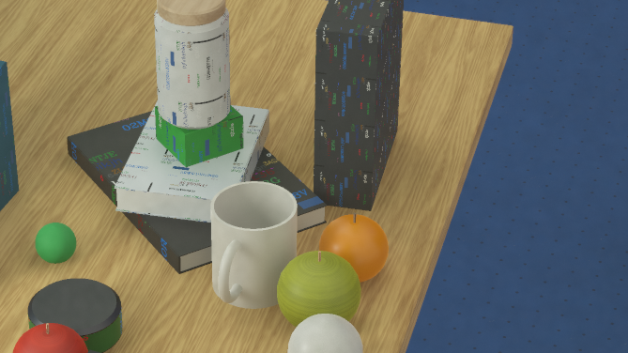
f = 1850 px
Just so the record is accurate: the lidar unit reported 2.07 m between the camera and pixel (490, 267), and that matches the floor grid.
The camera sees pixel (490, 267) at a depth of 2.07 m.
